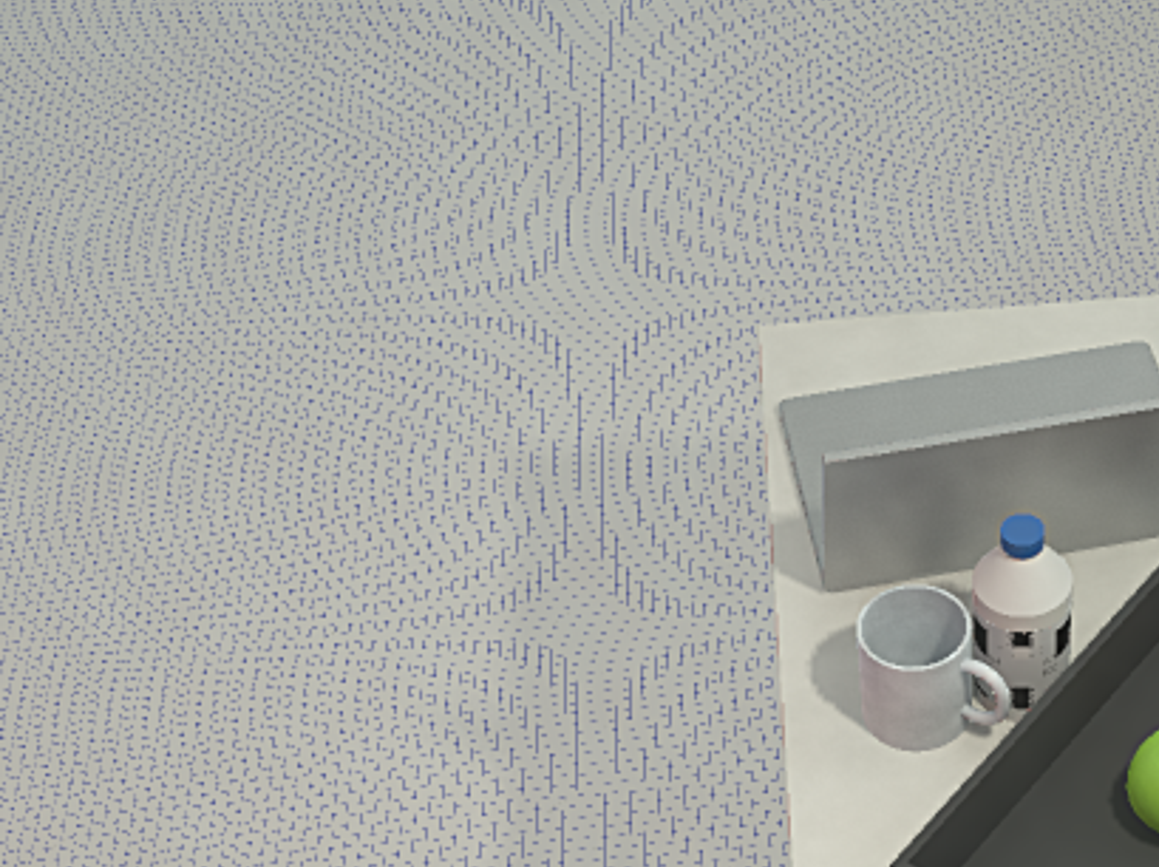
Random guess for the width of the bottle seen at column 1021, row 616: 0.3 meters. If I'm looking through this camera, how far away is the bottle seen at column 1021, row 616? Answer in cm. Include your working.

Physical size ≈ 6.6 cm
Edges: (973, 617), (1069, 617)
Size in the image = 1069 − 973 = 96 px
Focal length ≈ 2560 px
Distance from the camera = focal length × physical size ÷ size in the image = 2560 × 6.6 ÷ 96 = 176.0 cm
